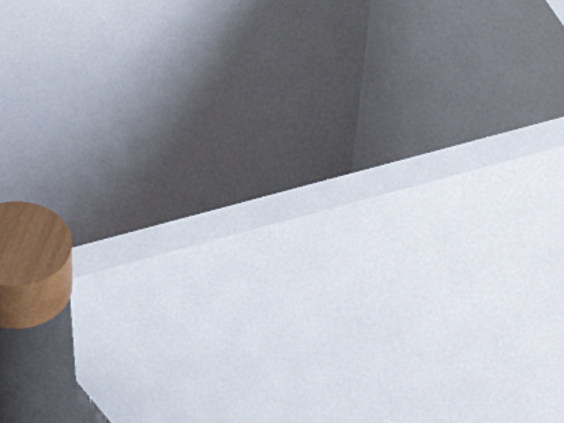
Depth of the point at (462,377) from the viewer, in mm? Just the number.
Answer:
878
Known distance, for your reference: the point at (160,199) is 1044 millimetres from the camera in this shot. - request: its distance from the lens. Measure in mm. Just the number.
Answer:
1044
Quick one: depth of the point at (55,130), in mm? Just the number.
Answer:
989
